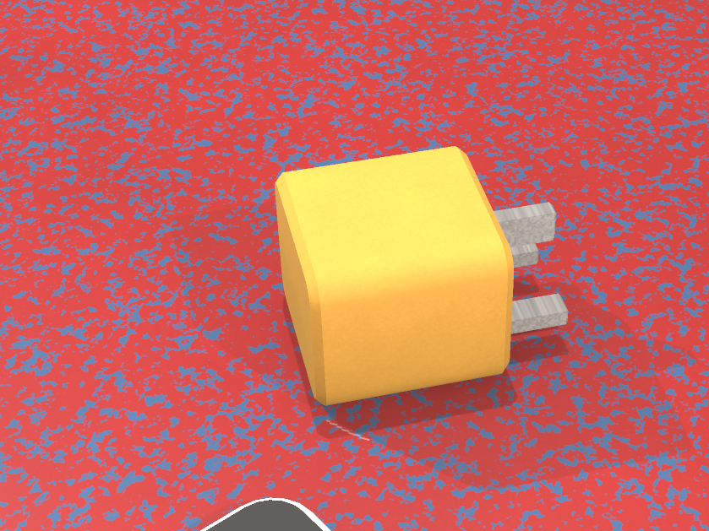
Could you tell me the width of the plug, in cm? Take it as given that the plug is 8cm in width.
8
